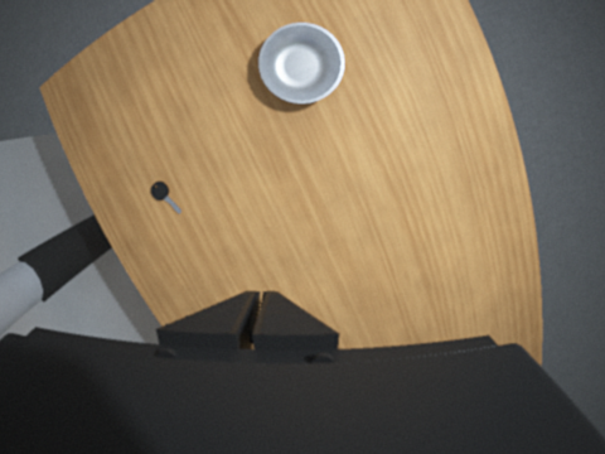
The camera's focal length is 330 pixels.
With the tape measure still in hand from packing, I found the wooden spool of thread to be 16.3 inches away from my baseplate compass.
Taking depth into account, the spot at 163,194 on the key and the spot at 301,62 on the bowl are 9 inches apart.
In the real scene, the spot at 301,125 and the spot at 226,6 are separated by 6.8 inches, point to point.
